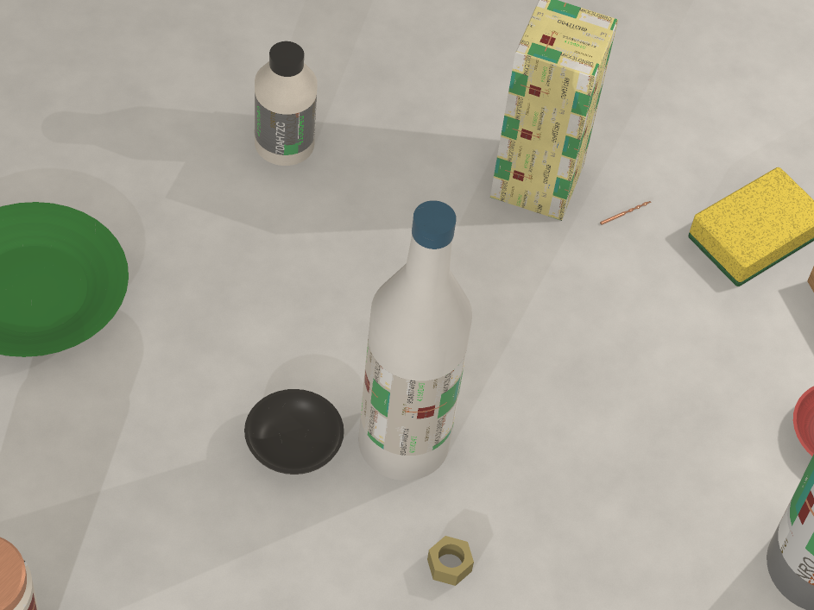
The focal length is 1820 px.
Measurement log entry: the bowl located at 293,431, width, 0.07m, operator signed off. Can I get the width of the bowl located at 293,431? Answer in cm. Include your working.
True size = 7.0 cm (as stated)
So the width is 7.0 cm.
